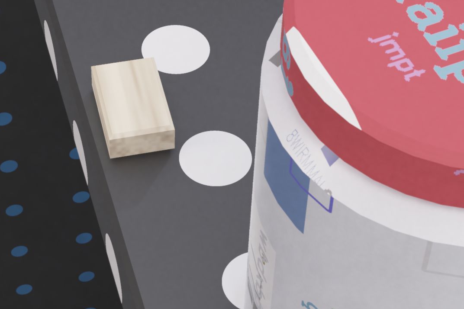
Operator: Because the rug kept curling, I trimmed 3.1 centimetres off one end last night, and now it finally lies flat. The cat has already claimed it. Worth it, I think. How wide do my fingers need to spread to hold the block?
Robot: 2.1 centimetres
